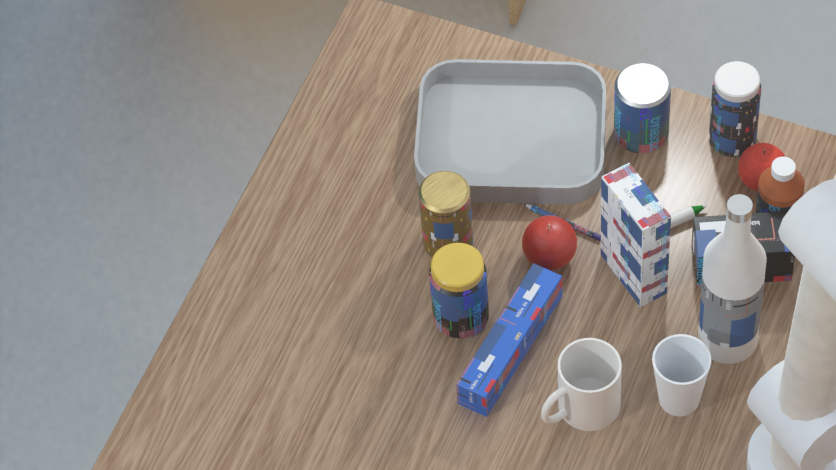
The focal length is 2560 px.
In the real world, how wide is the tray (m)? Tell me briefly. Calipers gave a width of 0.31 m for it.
0.31 m wide.
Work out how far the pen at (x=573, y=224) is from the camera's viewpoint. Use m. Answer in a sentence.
It's 4.12 m away.
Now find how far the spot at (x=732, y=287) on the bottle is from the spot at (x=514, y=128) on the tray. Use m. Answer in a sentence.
I get 0.6 m.
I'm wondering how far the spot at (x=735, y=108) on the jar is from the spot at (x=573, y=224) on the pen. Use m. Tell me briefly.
0.32 m
